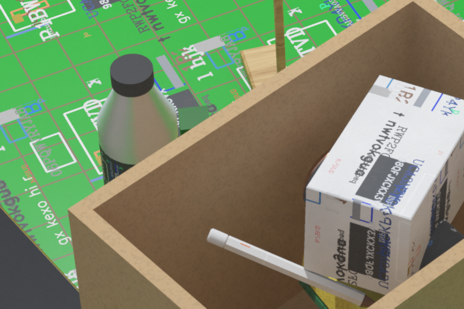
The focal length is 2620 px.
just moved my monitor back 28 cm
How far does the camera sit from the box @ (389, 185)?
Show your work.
Physical span ≈ 14.4 cm
Edges: (331, 277), (449, 96)
Span in the image = √((449 − 331)² + (277 − 96)²) = 216 px
Distance = focal length × physical span ÷ span in the image = 2620 × 14.4 ÷ 216 = 174.7 cm
